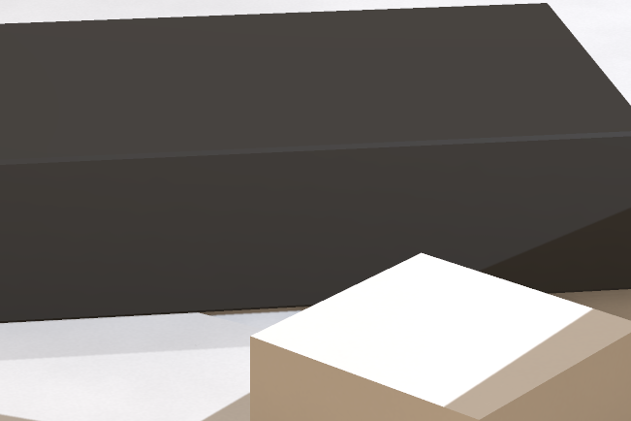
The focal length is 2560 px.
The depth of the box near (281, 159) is 518 millimeters.
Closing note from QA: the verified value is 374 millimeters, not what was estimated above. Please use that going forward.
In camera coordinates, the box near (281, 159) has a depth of 374 millimeters.
